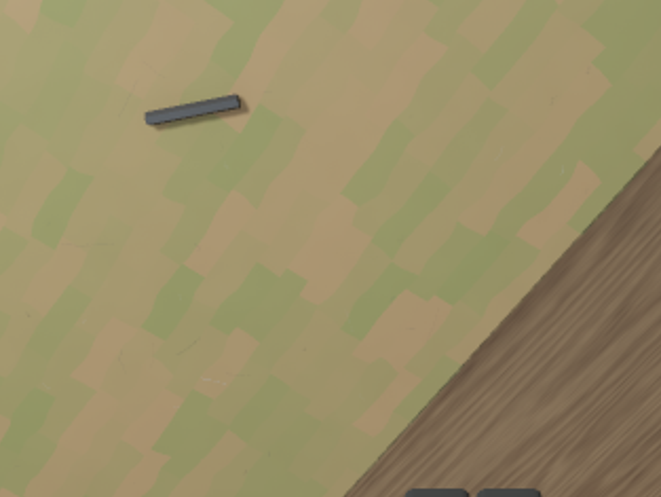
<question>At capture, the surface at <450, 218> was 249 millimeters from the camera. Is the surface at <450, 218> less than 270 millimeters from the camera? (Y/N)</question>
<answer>Y.</answer>
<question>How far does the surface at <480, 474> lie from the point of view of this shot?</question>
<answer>It's 994 millimeters away.</answer>
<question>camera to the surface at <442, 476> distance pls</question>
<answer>999 millimeters.</answer>
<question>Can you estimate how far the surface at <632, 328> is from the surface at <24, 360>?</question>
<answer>I get 761 millimeters.</answer>
